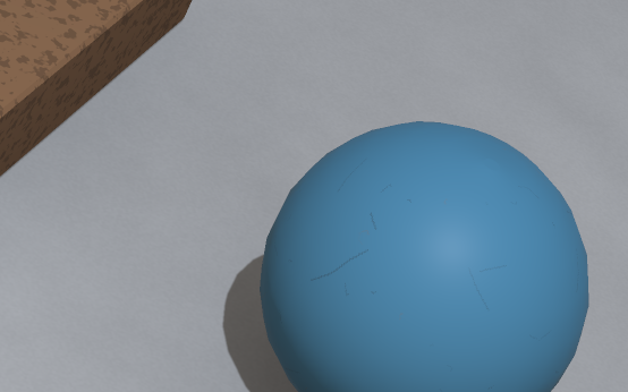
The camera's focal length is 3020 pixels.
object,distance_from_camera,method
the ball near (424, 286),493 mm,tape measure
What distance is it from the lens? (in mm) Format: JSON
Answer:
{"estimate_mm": 493}
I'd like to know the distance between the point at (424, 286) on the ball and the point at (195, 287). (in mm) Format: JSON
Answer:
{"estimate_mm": 64}
